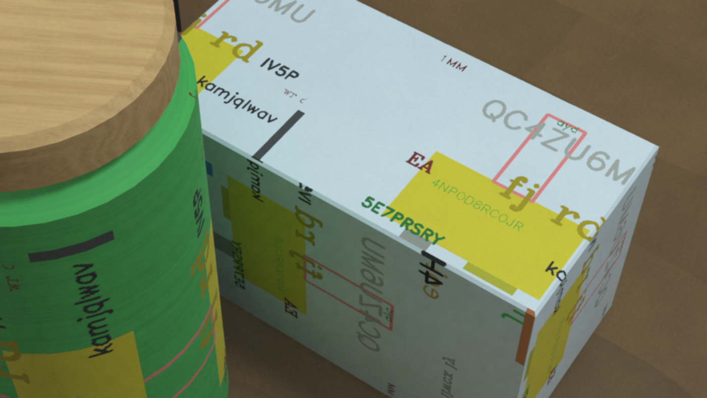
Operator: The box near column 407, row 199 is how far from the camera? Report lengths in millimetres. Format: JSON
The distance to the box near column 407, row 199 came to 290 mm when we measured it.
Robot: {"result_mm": 290}
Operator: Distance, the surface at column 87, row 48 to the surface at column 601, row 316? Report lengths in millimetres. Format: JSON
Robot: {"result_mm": 174}
